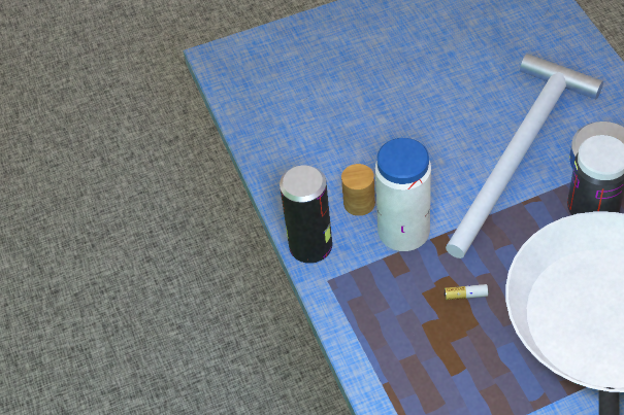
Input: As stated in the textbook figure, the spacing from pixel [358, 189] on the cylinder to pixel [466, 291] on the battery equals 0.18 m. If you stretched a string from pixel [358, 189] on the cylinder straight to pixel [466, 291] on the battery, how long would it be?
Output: 0.18 m.
